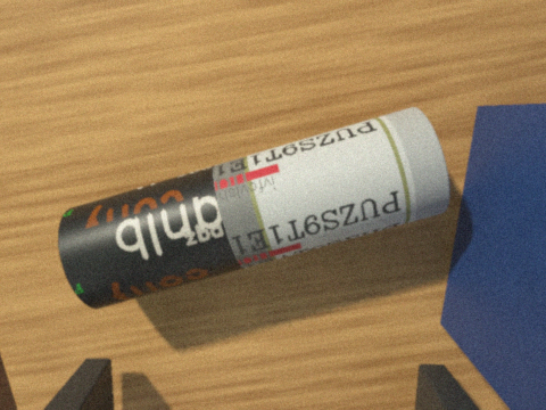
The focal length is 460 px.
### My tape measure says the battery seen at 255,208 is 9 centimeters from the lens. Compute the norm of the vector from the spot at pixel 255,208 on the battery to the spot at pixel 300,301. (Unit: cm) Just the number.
4

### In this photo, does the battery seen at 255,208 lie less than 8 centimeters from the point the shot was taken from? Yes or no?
no

